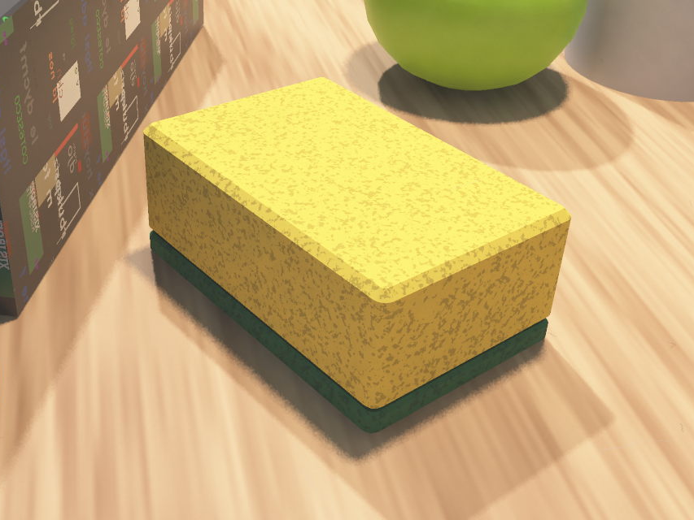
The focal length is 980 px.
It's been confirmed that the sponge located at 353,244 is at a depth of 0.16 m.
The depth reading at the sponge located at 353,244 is 0.16 m.
